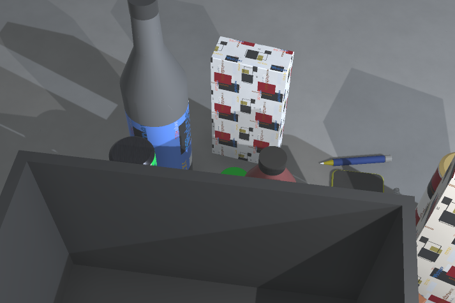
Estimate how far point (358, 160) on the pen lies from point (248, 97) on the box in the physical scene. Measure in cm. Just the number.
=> 20.1
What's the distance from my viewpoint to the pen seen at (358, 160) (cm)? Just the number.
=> 84.2
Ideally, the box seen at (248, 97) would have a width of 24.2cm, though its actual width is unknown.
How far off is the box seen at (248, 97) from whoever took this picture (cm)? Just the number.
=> 73.9
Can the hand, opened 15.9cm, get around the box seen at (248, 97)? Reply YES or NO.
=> YES
